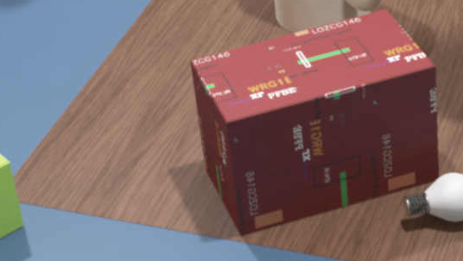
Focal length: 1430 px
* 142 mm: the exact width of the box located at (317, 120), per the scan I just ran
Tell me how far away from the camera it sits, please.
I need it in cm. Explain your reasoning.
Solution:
Real span ≈ 14.2 cm (from the question)
Opposite edges: (202, 151), (436, 90)
Span in the image = √((436 - 202)² + (151 - 90)²) = 242 px
Distance = focal length · real span / span in the image = 1430 · 14.2 / 242 = 83.9 cm
